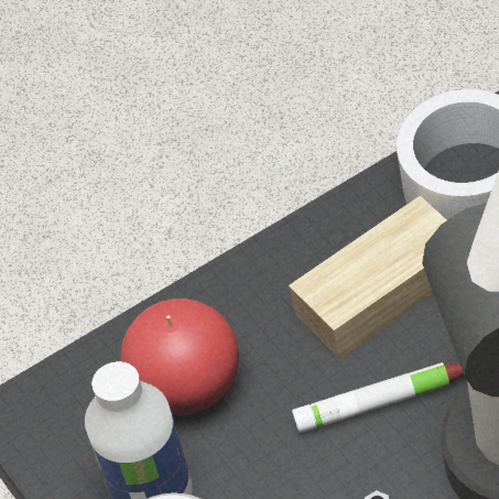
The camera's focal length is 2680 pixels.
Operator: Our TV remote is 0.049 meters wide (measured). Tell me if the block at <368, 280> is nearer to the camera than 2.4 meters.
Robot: yes
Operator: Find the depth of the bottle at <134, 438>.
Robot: 1.7 meters
